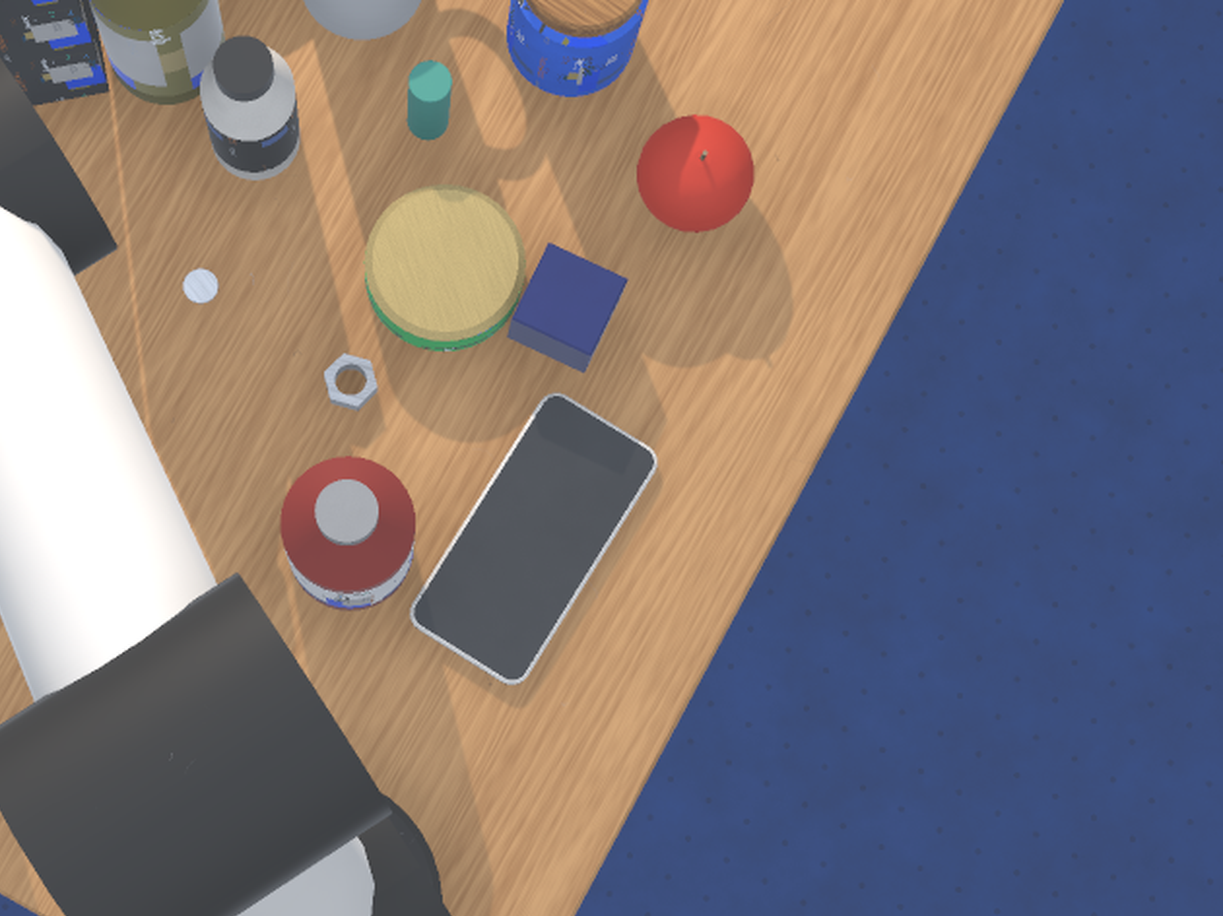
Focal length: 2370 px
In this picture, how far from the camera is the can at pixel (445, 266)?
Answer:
around 124.7 centimetres
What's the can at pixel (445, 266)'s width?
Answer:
around 8.4 centimetres
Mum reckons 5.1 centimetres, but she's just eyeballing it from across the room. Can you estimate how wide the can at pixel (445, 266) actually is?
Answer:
around 8.4 centimetres
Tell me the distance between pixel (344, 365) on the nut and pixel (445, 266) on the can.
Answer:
around 7.5 centimetres
